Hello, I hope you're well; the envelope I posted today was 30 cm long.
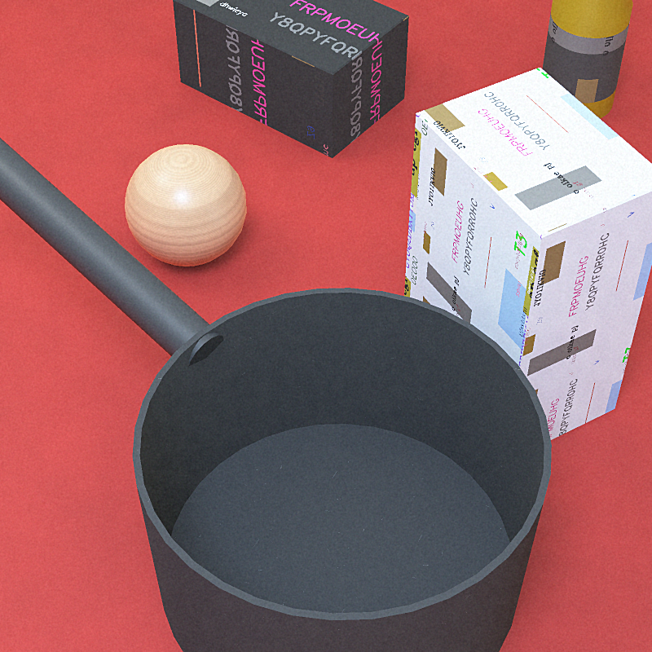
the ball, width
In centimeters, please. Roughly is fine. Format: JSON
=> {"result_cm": 6}
